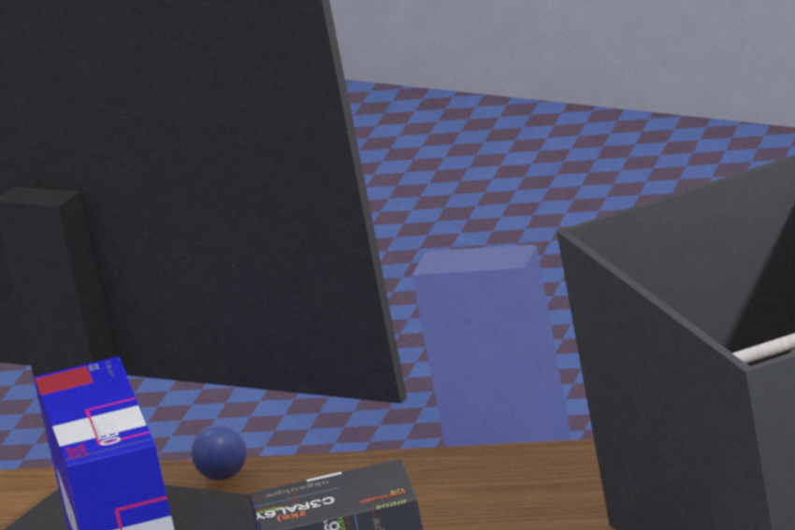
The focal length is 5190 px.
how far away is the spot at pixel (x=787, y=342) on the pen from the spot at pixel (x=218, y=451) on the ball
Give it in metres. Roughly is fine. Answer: Close to 0.5 m.
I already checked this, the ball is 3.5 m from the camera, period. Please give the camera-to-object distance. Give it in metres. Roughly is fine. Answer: I'll go with the given 3.5 m.
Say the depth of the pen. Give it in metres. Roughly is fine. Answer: 3.2 m from the camera.
